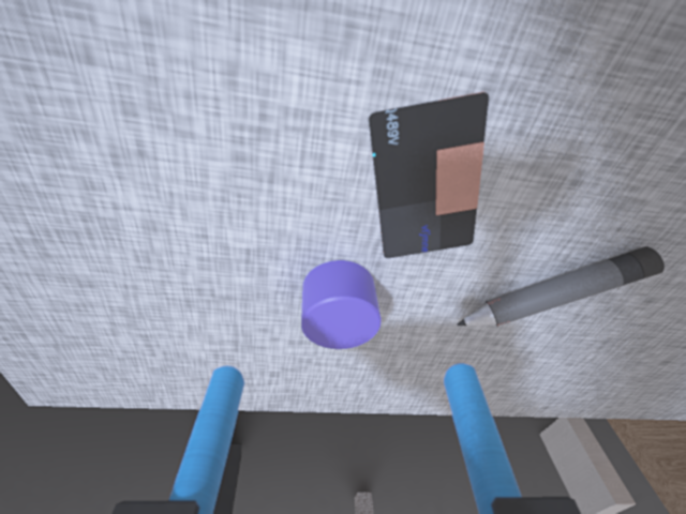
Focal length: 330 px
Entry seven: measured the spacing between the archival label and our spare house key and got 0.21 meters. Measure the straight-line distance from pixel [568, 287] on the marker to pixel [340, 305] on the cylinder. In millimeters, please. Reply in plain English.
Measured point to point, pixel [568, 287] on the marker and pixel [340, 305] on the cylinder are 145 mm apart.
